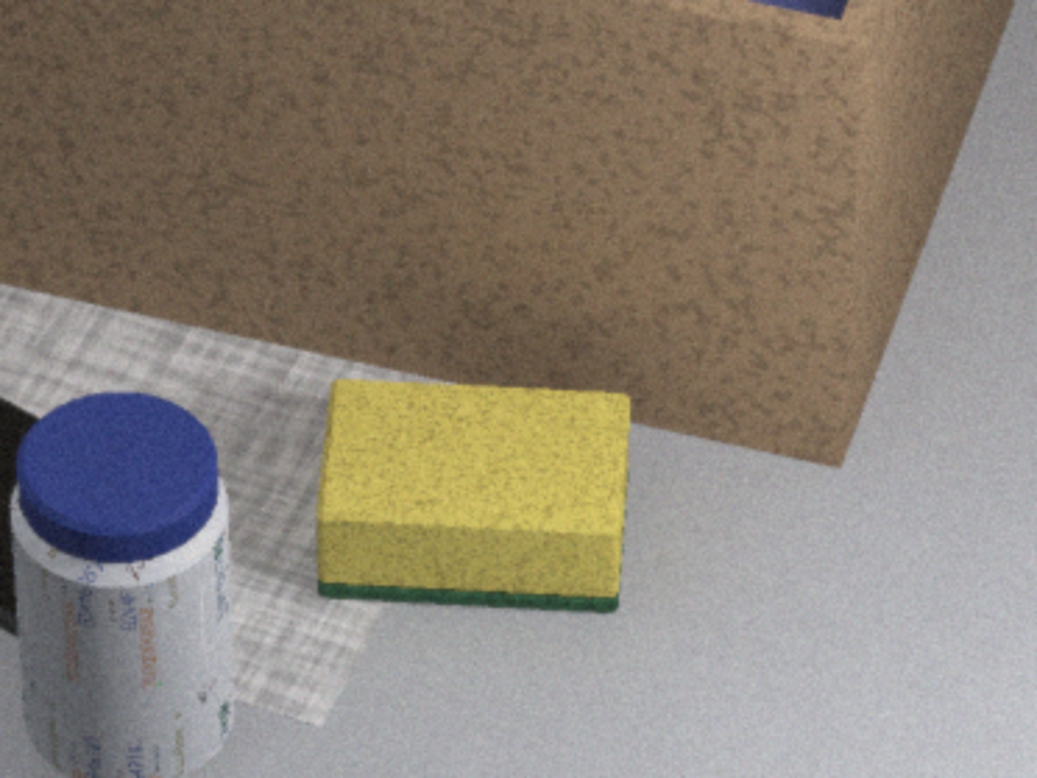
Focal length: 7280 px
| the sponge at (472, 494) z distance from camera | 2.1 metres |
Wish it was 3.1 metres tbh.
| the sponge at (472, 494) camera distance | 2.1 metres |
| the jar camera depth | 2 metres |
